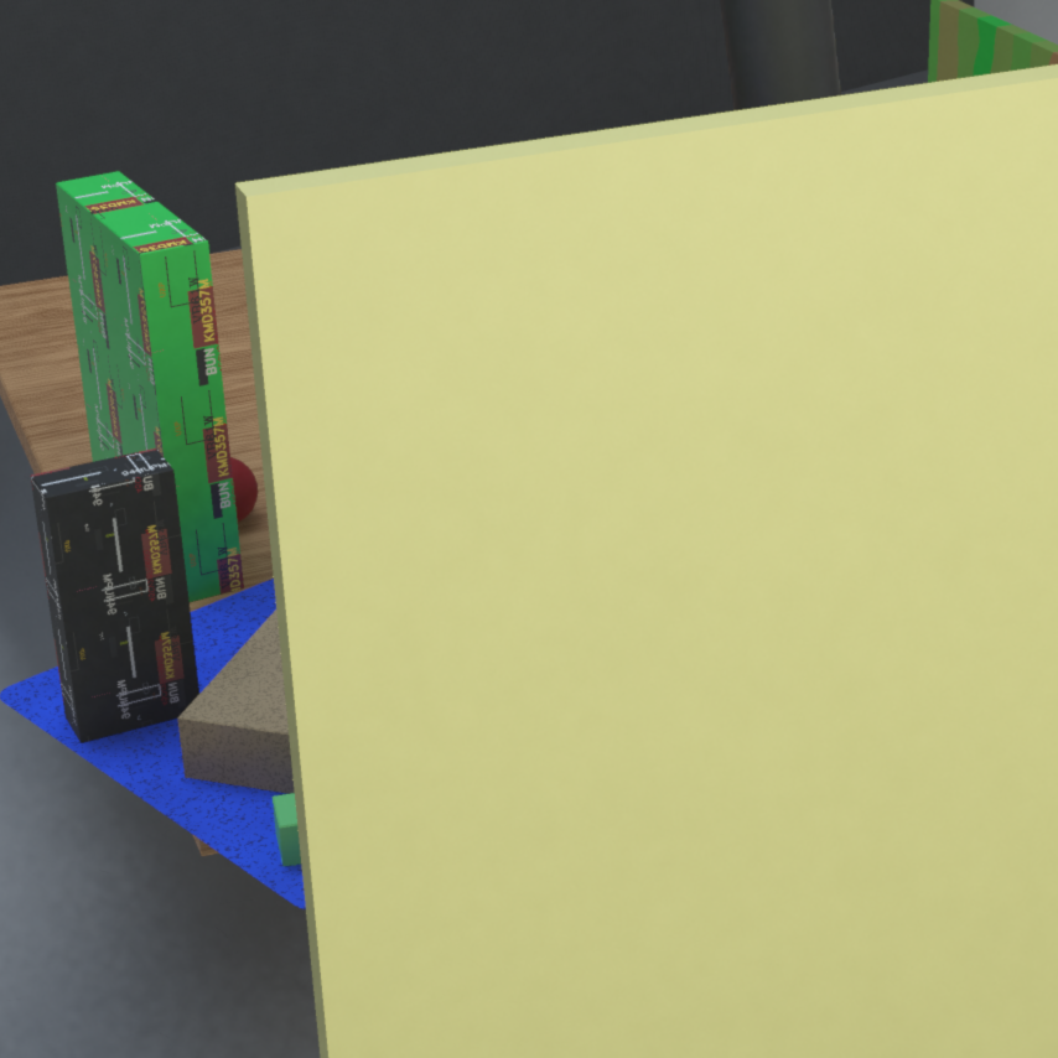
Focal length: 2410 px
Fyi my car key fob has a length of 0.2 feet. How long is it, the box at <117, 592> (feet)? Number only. 0.6
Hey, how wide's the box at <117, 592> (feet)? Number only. 0.3
